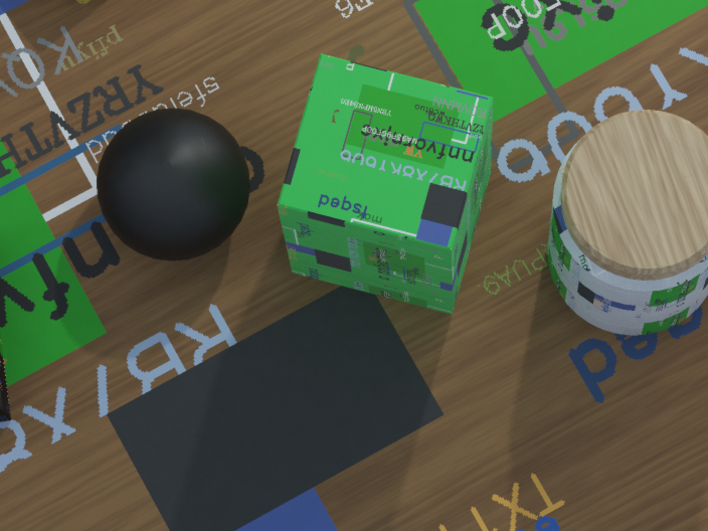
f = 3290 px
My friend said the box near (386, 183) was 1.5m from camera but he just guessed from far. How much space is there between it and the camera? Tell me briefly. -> Roughly 1.34m.
